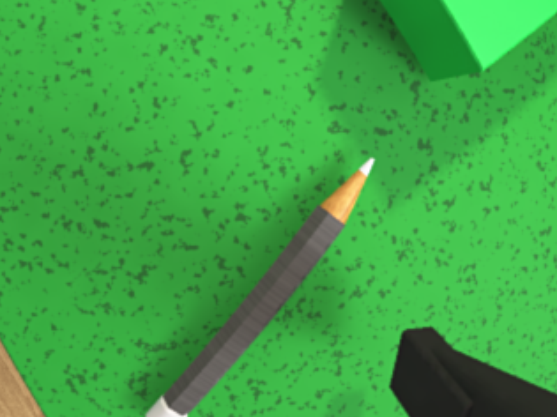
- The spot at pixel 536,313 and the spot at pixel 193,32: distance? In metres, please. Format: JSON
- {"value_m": 0.138}
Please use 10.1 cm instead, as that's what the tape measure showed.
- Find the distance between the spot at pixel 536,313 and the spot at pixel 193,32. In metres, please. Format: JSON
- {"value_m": 0.101}
